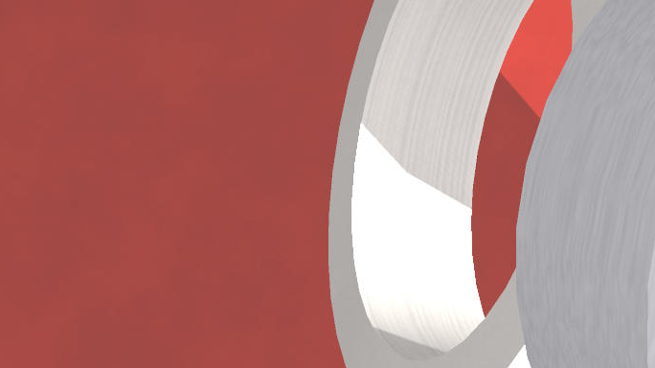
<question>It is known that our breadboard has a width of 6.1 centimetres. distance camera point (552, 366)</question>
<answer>around 15.7 centimetres</answer>
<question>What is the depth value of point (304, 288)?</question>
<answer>around 112.7 centimetres</answer>
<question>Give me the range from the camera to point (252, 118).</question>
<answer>around 114.5 centimetres</answer>
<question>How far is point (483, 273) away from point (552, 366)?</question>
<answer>around 98.2 centimetres</answer>
